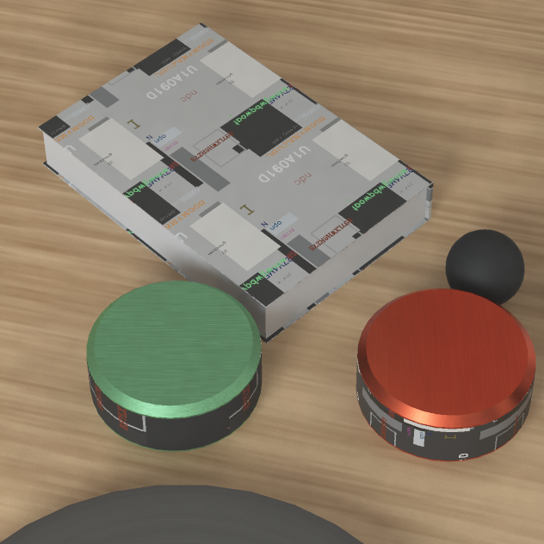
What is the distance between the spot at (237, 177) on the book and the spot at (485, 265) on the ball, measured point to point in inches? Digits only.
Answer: 5.6
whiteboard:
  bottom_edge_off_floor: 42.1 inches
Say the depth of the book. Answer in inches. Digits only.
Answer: 39.3
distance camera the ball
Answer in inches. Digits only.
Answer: 37
